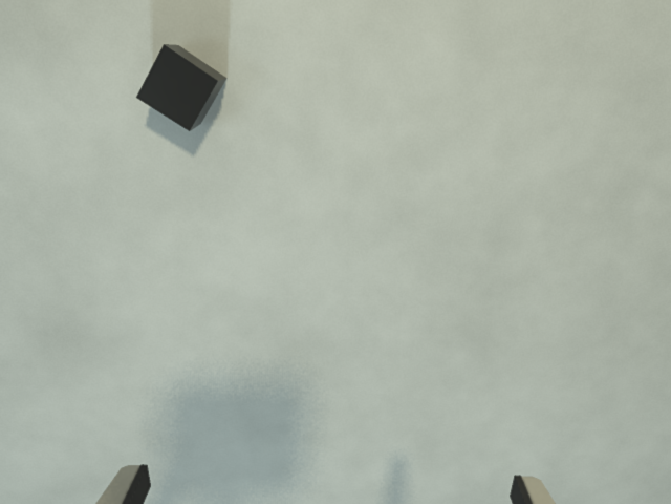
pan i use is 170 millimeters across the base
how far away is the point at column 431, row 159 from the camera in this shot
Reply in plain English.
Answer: The camera sees the point at column 431, row 159 at a depth of 244 millimeters.
